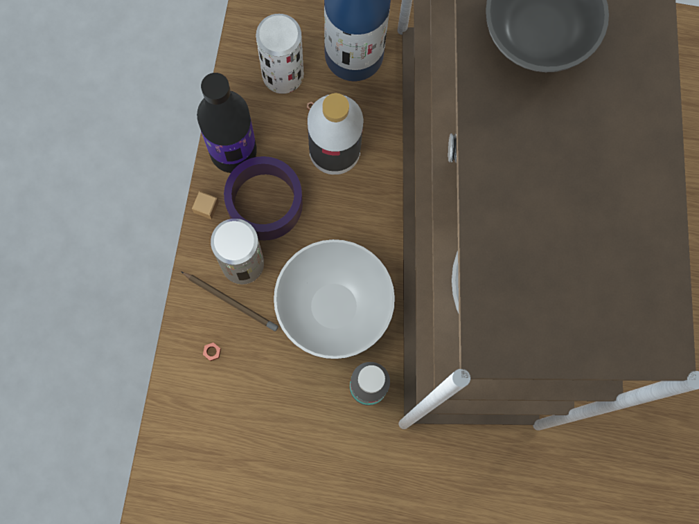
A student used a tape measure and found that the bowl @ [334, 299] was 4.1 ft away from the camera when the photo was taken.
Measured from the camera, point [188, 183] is 7.1 ft away.
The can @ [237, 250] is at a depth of 3.7 ft.
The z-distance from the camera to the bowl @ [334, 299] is 4.1 ft.
